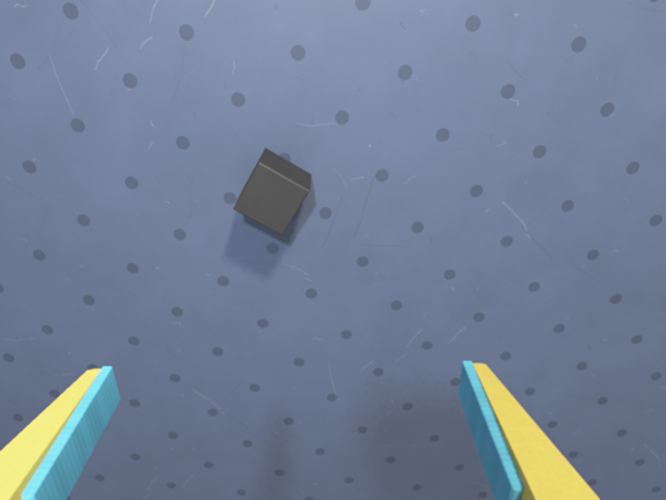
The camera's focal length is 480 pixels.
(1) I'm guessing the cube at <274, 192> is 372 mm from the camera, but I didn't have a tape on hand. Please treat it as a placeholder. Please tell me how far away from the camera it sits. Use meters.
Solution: 0.322 m
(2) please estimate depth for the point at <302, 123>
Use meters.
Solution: 0.34 m
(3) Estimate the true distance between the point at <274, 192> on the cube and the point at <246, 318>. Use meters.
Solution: 0.138 m
